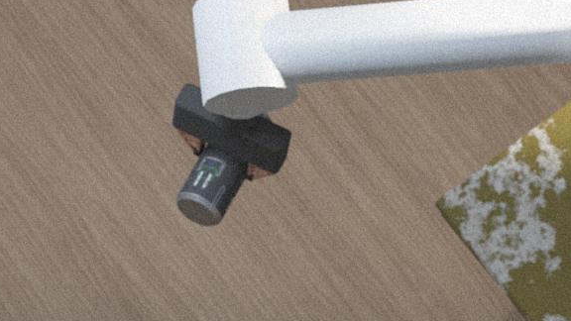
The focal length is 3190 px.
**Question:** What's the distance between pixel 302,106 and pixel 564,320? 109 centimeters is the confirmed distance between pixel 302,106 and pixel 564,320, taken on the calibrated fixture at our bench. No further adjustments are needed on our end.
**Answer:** Straight line: 109 centimeters.

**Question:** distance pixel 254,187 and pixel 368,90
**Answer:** Straight line: 25 centimeters.

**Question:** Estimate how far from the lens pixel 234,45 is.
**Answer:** It's 401 centimeters away.

